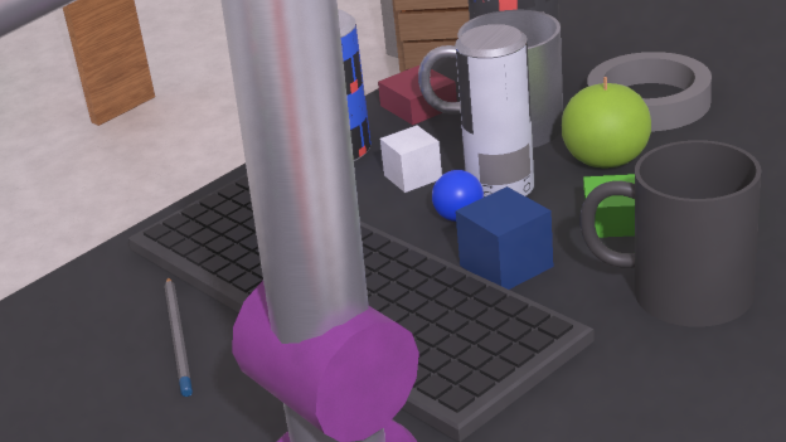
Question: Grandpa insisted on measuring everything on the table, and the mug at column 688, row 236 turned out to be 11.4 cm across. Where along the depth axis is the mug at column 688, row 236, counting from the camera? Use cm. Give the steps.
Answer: Physical size = 11.4 cm (given)
Endpoints: (580, 226), (756, 236)
Size in pixels = sqrt((756 - 580)^2 + (236 - 226)^2) = 176 px
Focal length: about 1320 px
Depth = focal length * physical size / size in pixels = 1320 * 11.4 / 176 = 85.5 cm
